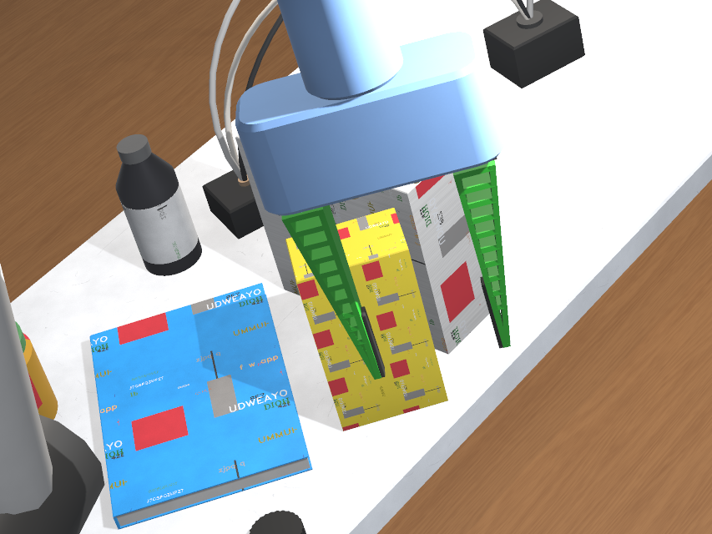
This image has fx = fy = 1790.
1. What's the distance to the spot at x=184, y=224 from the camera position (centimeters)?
171 centimeters
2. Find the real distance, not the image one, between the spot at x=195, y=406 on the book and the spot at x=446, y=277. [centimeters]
25 centimeters
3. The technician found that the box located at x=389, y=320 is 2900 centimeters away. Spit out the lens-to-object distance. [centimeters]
2900 centimeters can't be right. It looks like about 145 centimeters.
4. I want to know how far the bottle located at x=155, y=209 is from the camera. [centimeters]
169 centimeters
